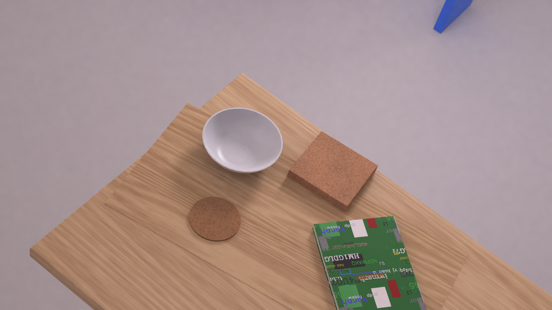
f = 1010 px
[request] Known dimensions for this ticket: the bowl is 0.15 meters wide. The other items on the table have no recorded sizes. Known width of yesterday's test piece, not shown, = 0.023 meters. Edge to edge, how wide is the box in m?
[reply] Approx. 0.13 meters.
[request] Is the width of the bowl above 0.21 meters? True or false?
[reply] False.
